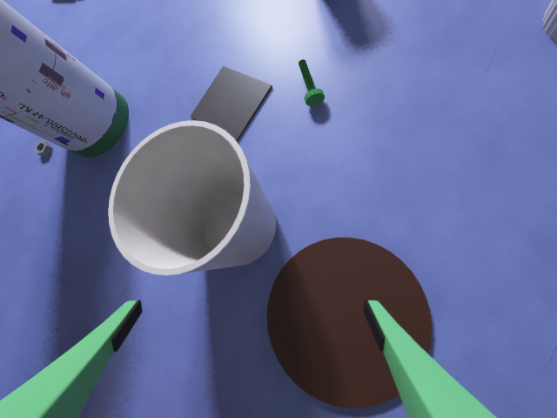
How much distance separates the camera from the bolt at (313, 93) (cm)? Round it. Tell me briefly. The bolt at (313, 93) sits 23 centimetres from the camera.
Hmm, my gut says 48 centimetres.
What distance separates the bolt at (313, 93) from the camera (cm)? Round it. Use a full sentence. In camera coordinates, the bolt at (313, 93) has a depth of 23 centimetres.
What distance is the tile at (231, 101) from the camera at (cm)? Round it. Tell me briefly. The tile at (231, 101) is at a depth of 26 centimetres.
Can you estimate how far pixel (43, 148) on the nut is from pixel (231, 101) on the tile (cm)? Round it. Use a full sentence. In the real scene, pixel (231, 101) on the tile and pixel (43, 148) on the nut are separated by 19 centimetres, point to point.
